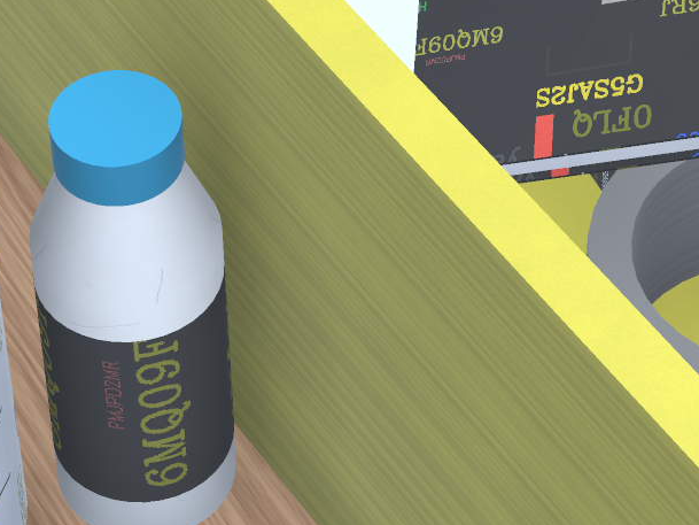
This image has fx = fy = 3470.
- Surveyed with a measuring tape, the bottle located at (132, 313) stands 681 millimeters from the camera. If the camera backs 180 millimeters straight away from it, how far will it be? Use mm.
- 861 millimeters
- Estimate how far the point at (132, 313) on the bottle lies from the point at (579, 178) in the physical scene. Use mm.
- 155 millimeters
